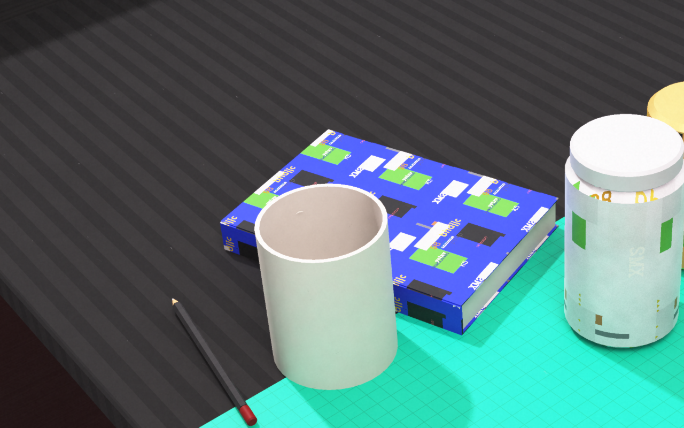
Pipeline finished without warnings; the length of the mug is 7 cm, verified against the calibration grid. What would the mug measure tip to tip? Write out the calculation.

Real size = 7.0 cm, as given
There's nothing to calculate: the length is 7.0 cm.
